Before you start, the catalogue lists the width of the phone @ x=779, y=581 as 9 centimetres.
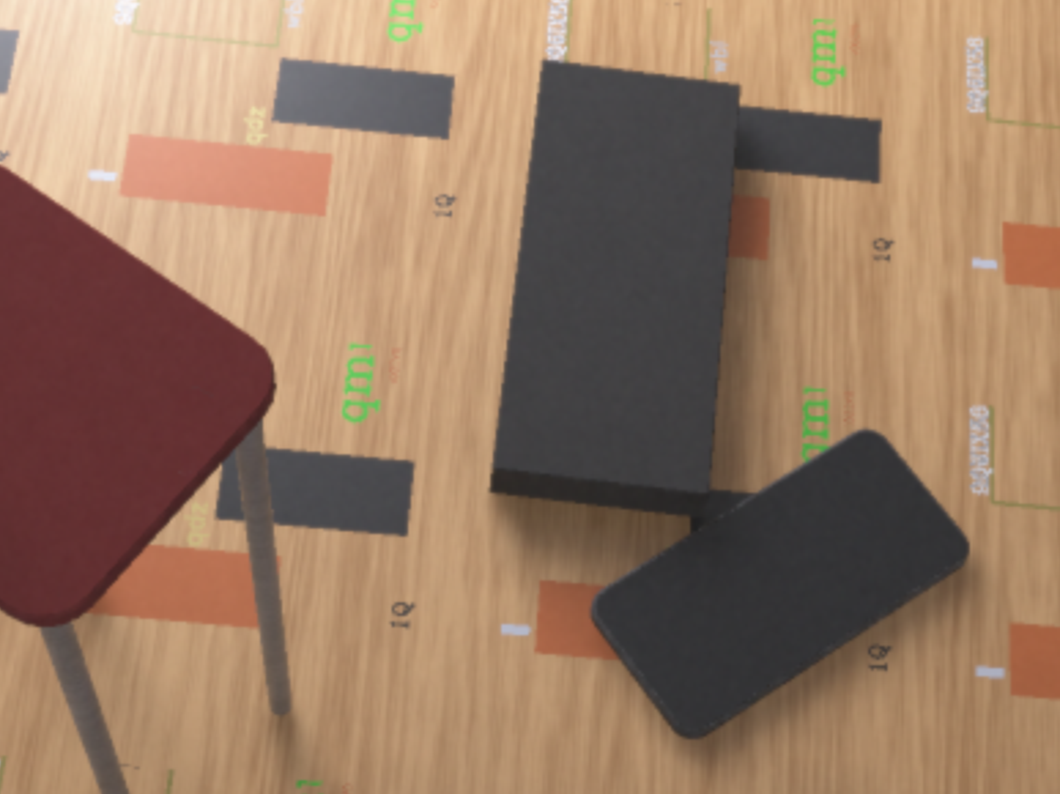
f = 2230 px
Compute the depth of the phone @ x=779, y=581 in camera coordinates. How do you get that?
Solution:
Physical span ≈ 9.0 cm (given)
Opposite edges: (731, 507), (828, 653)
Span in pixels = sqrt((828 - 731)^2 + (653 - 507)^2) = 175 px
Distance = focal length * physical span / span in pixels = 2230 * 9.0 / 175 = 114.7 cm
